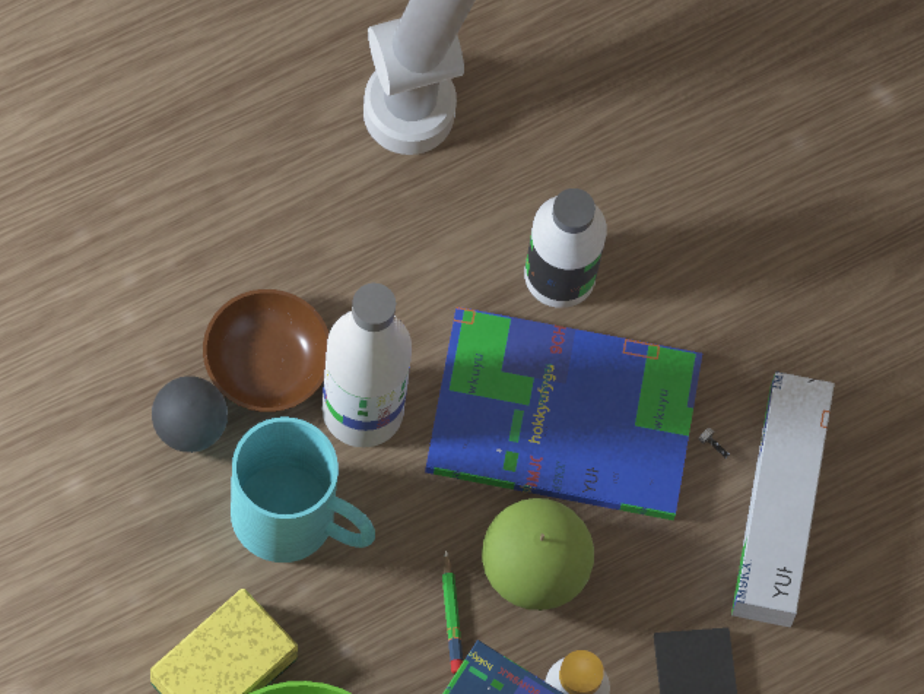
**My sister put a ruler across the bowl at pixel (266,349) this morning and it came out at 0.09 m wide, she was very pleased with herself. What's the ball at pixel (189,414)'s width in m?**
0.05 m

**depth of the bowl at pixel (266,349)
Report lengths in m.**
3.54 m

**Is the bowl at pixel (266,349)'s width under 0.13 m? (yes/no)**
Yes

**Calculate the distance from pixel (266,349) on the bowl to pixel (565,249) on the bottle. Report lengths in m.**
0.24 m

